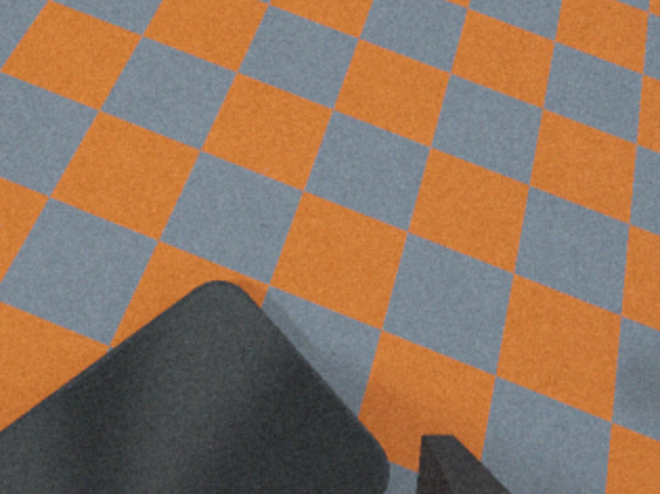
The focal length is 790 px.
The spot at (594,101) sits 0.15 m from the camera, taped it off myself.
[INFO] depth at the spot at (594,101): 0.15 m
